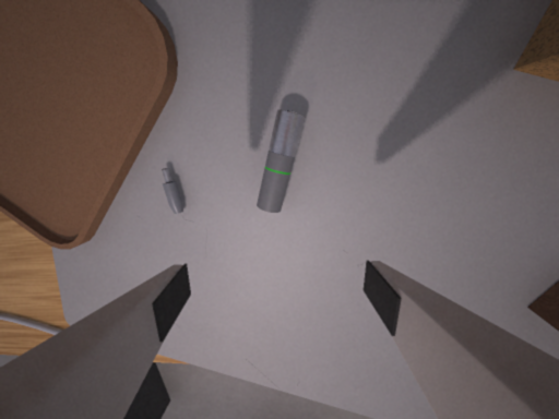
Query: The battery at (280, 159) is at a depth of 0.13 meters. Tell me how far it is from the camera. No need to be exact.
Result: The z-distance from the camera to the battery at (280, 159) is 0.13 meters.
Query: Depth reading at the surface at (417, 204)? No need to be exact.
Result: Seen from the camera, the surface at (417, 204) lies at a depth of 0.14 meters.
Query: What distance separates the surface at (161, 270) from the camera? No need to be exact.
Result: Relative to the camera, the surface at (161, 270) sits at a depth of 0.19 meters.
